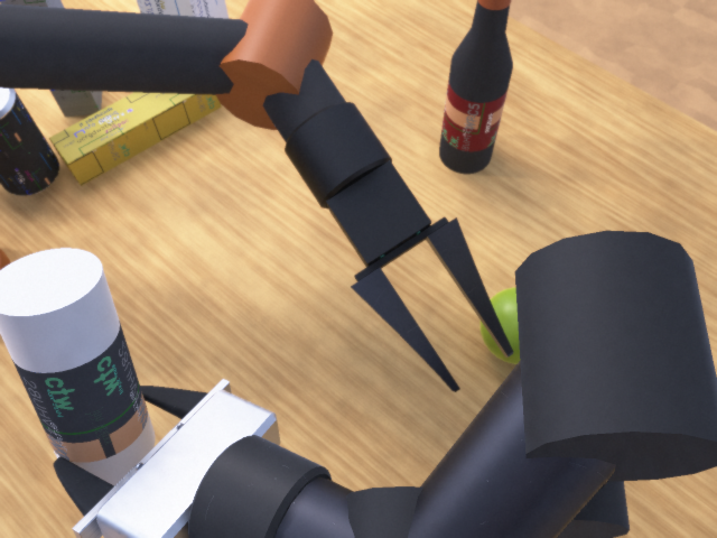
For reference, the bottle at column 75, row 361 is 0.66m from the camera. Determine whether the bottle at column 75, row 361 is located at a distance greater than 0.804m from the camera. no
